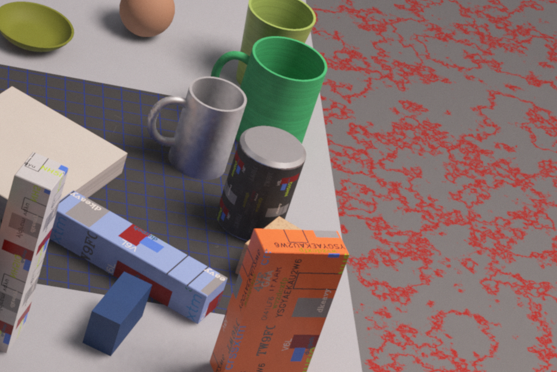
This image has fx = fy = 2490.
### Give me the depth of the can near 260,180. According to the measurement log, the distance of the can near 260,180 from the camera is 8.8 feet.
8.8 feet, going by the figure you gave.

